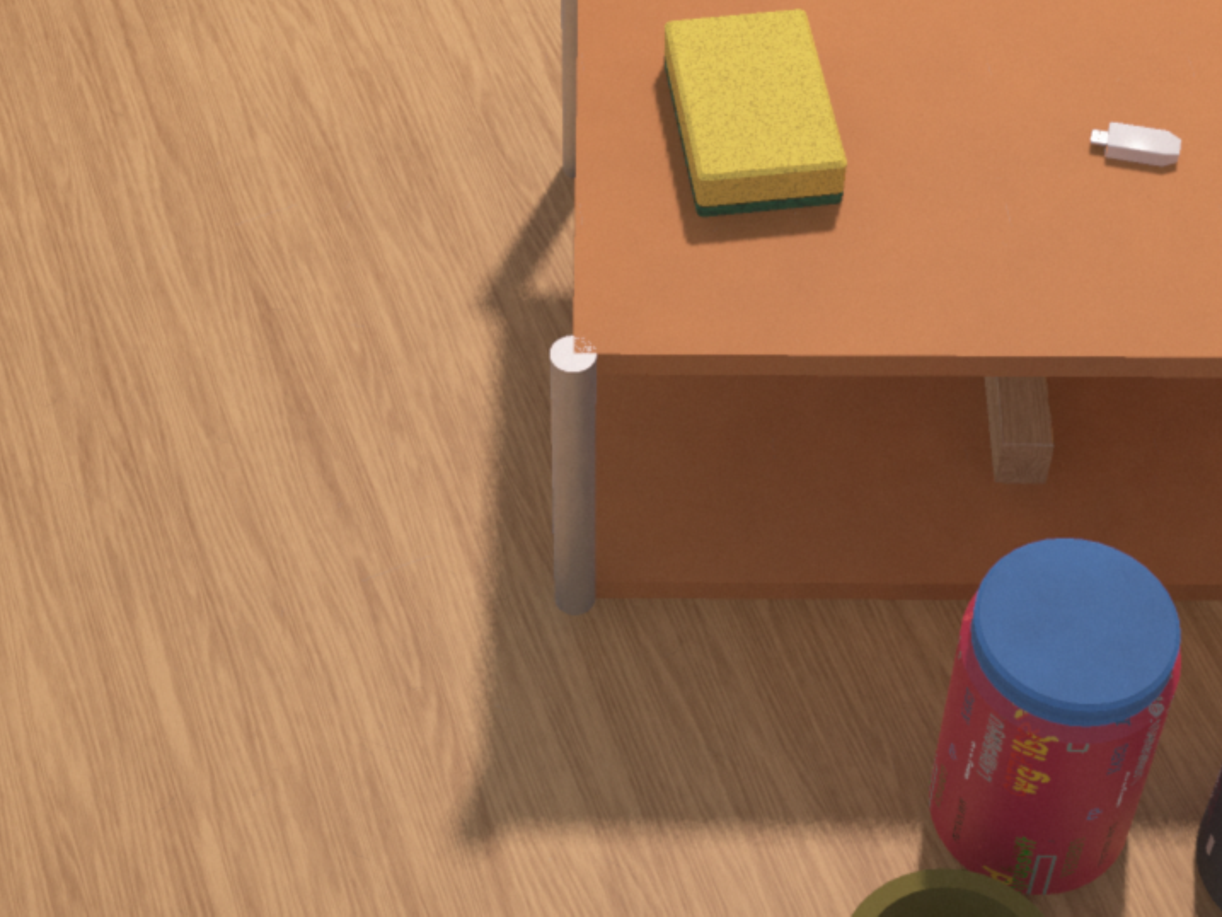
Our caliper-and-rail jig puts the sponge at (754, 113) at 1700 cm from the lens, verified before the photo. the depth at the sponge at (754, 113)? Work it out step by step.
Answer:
1700 cm can't be right, so I'll go by the picture.
True size ~ 6.7 cm
Opposite edges: (679, 128), (828, 96)
Size in the image = sqrt((828 - 679)**2 + (128 - 96)**2) = 152 px
Focal length ~ 2540 px
Depth = focal length * true size / size in the image = 2540 * 6.7 / 152 = 112.0 cm
